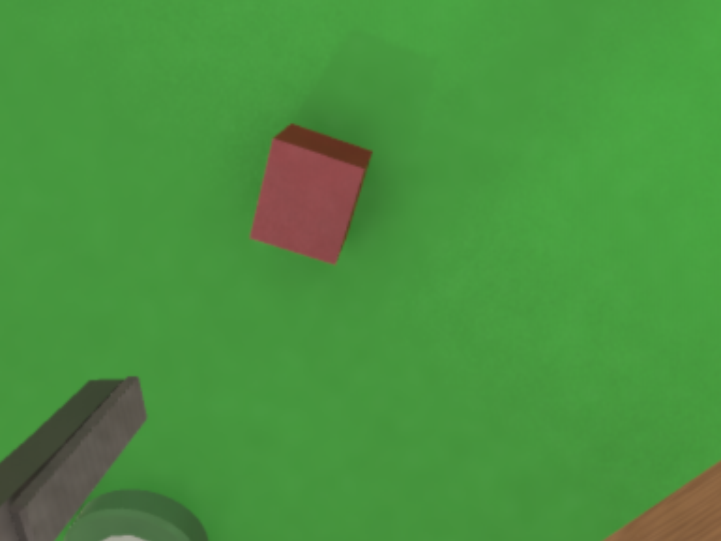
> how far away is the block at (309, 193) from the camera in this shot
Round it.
30 cm
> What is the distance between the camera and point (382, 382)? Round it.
38 cm
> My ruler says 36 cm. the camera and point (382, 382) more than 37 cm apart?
Nope
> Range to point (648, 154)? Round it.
29 cm
